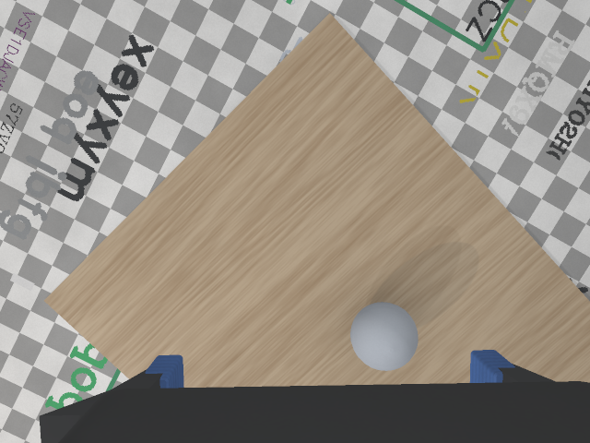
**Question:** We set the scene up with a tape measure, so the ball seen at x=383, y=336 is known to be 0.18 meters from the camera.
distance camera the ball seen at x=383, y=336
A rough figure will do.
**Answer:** 0.18 meters

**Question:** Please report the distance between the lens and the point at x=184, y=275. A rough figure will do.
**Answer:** roughly 0.21 meters

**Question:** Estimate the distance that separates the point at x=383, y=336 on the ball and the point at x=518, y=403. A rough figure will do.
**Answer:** roughly 0.13 meters

